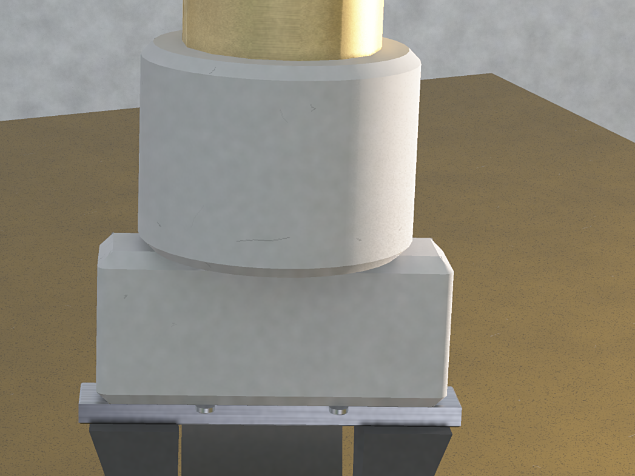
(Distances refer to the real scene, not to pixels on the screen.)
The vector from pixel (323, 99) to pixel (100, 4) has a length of 351.9cm.
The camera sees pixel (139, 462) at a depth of 51.2cm.
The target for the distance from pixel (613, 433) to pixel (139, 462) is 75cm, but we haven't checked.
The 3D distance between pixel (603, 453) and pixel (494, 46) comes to 278.7cm.
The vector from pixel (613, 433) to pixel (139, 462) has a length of 76cm.
